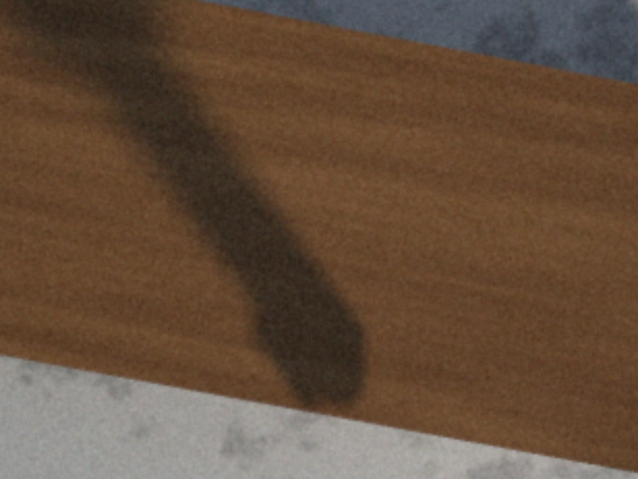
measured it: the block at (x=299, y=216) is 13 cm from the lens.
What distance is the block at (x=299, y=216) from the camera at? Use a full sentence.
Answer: Relative to the camera, the block at (x=299, y=216) sits at a depth of 13 cm.
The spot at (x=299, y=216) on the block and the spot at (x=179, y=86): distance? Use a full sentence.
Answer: A string stretched from the spot at (x=299, y=216) on the block to the spot at (x=179, y=86) would measure 2.8 cm.
